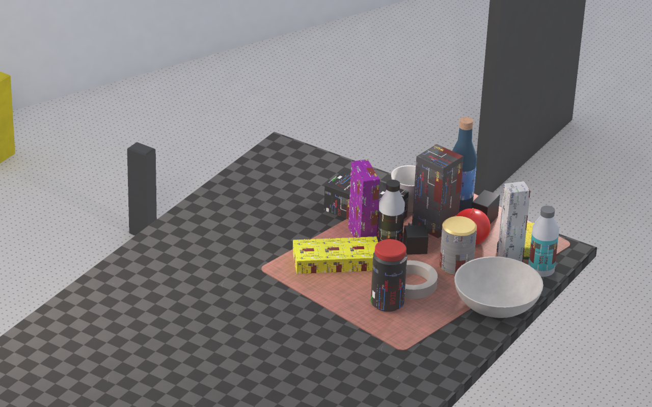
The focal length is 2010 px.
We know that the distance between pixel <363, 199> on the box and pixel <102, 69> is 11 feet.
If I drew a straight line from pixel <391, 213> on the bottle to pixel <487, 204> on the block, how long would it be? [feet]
1.1 feet
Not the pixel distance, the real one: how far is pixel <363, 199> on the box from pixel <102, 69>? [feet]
11 feet
